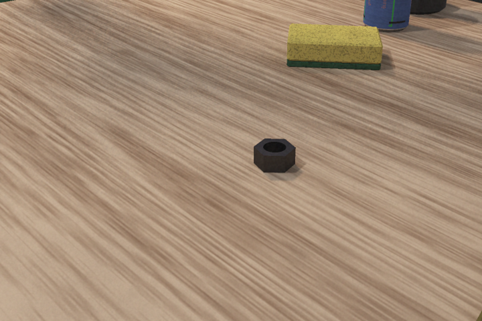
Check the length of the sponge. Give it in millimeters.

91 millimeters

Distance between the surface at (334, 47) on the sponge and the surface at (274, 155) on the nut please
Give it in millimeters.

211 millimeters

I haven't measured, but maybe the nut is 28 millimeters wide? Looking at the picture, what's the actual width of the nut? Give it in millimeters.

29 millimeters

